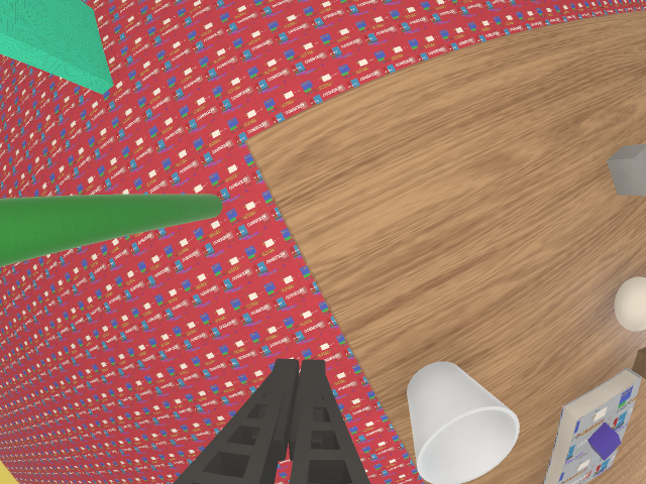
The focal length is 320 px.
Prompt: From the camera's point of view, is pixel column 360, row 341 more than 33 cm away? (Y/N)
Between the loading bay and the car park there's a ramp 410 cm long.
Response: N

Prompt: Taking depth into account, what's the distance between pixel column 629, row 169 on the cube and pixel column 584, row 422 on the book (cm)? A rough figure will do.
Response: 28 cm

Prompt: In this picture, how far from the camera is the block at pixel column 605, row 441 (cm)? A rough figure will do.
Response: 21 cm

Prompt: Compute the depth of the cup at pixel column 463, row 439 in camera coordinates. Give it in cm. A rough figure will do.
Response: 21 cm

